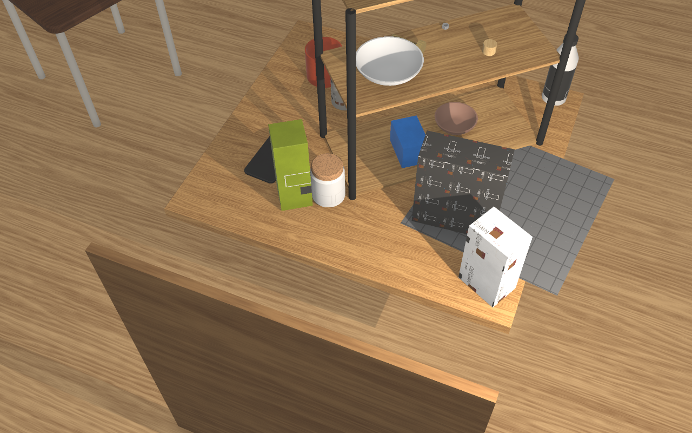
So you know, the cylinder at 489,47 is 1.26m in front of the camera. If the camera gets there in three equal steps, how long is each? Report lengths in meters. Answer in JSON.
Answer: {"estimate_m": 0.42}
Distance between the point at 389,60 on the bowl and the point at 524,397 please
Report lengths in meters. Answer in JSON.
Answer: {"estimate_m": 0.97}
